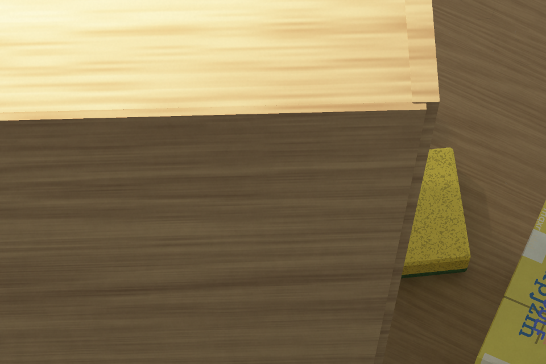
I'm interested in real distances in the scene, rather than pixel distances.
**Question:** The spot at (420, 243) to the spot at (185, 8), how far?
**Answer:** 58 centimetres

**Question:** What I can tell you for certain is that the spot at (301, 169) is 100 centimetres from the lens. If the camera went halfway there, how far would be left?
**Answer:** 50 centimetres

